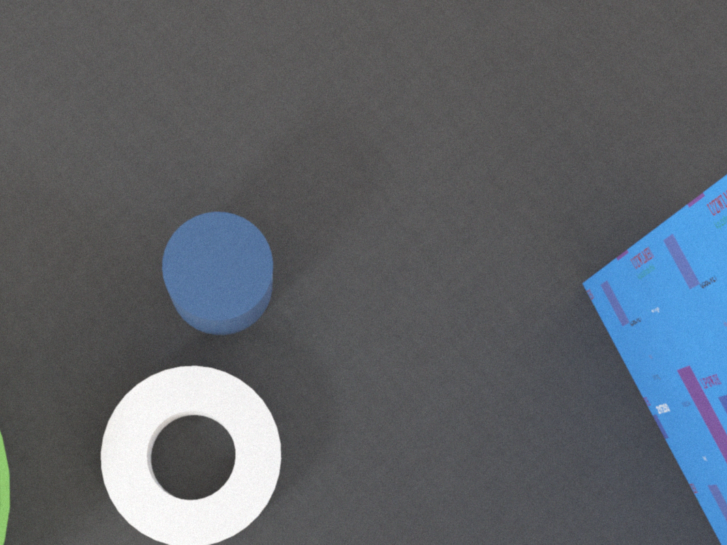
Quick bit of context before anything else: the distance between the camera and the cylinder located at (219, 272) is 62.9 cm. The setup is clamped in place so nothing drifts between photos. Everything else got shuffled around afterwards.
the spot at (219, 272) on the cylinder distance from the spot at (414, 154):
12.9 cm
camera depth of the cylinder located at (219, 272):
62.9 cm
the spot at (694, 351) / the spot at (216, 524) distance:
22.9 cm
